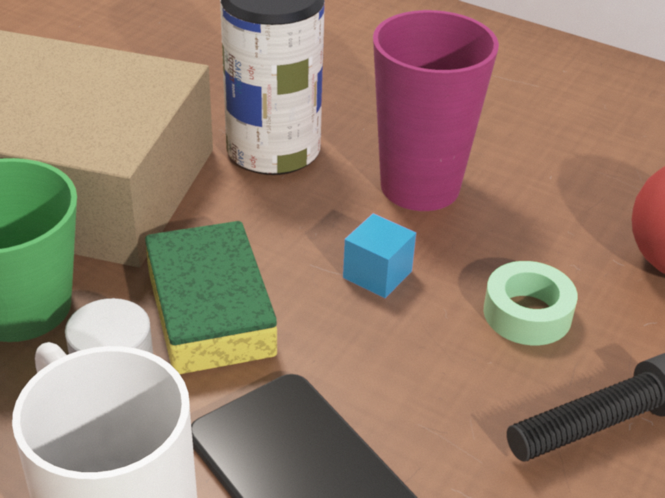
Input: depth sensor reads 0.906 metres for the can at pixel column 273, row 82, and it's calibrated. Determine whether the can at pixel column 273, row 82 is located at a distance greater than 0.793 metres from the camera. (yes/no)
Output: Yes.
